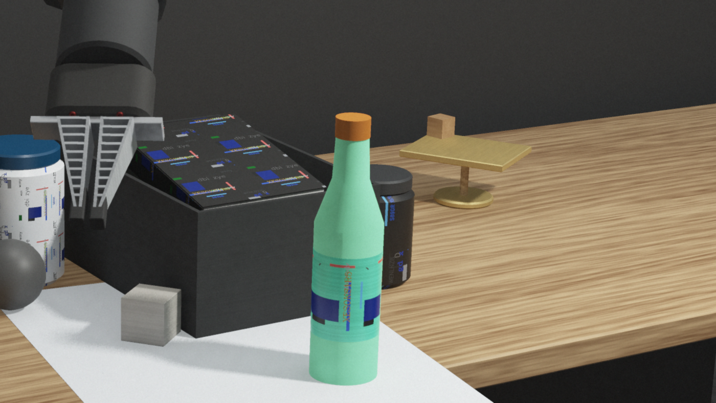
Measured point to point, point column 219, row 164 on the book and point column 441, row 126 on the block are 0.44 m apart.
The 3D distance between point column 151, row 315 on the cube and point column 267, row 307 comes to 0.12 m.
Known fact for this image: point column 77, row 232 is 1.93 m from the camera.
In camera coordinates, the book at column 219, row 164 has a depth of 1.86 m.
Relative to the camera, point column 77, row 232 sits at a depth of 1.93 m.
